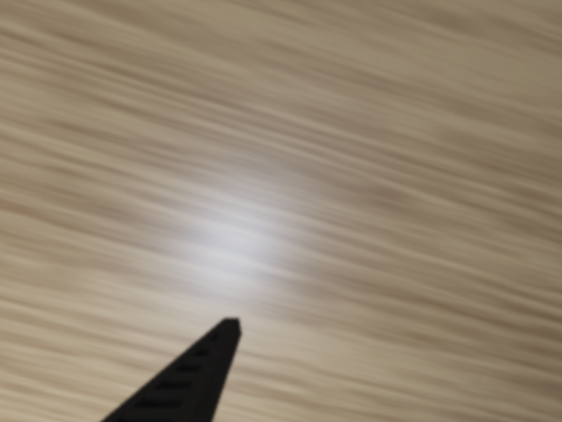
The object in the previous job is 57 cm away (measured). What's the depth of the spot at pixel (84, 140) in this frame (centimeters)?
30.7 cm
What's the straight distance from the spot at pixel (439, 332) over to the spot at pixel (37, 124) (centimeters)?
23.6 cm
